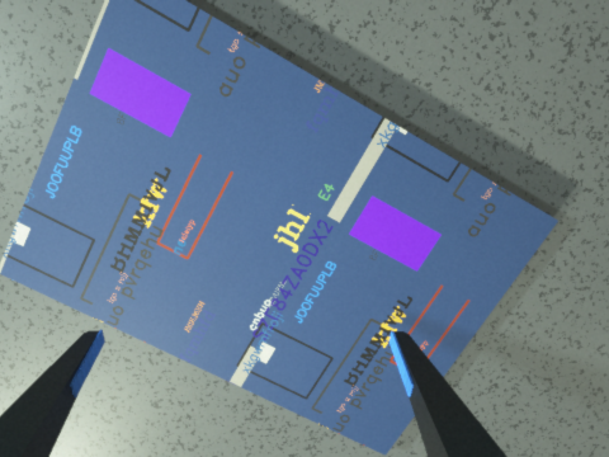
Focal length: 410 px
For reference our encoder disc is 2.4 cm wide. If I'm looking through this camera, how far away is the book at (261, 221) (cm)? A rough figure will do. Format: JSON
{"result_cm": 21}
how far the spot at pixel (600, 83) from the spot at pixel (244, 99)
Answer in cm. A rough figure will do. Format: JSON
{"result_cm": 18}
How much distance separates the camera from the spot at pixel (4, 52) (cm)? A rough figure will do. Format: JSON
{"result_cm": 20}
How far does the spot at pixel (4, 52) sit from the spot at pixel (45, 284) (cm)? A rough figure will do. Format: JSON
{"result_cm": 12}
